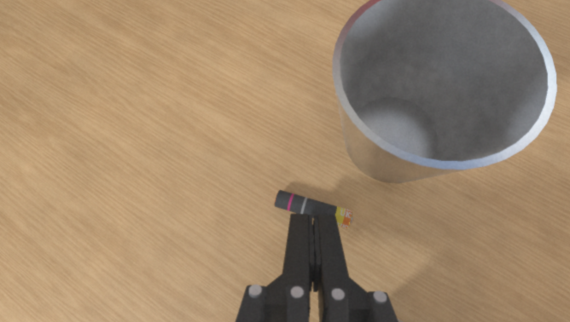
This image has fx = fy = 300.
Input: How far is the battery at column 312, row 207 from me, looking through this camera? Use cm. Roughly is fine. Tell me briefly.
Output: Looks like 17cm.
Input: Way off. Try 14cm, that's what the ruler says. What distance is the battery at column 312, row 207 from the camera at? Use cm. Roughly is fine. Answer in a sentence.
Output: The camera is 14cm from the battery at column 312, row 207.
